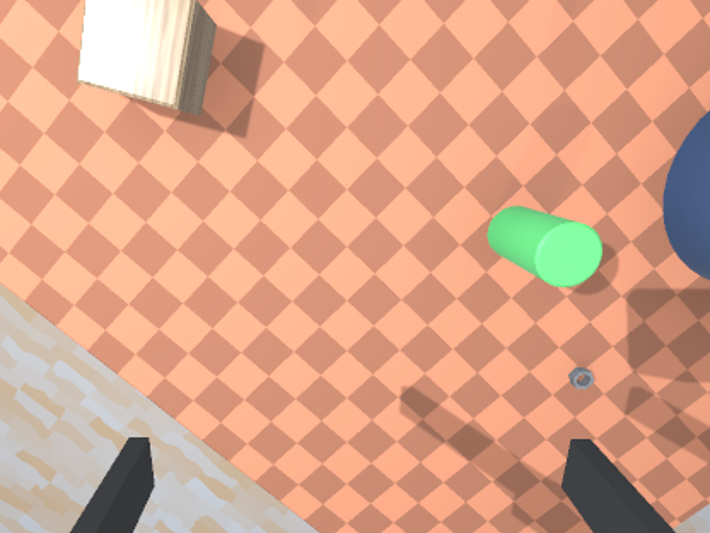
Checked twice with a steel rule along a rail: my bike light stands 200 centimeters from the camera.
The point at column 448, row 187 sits 21.8 centimeters from the camera.
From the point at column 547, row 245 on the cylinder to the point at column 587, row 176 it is 6.9 centimeters.
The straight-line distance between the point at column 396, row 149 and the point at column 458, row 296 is 7.8 centimeters.
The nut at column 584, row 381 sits 24.7 centimeters from the camera.
